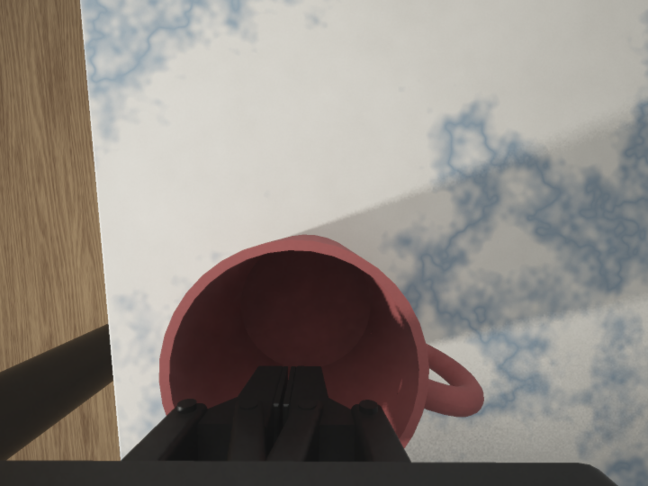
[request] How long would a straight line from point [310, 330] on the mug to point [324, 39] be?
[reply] 164 mm
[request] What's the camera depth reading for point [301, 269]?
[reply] 198 mm
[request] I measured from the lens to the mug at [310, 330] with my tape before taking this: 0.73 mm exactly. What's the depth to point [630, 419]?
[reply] 209 mm
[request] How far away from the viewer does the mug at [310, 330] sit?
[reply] I think there's been a mix-up: it looks like 199 mm, not 0.73 mm.
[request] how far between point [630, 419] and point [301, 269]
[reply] 214 mm
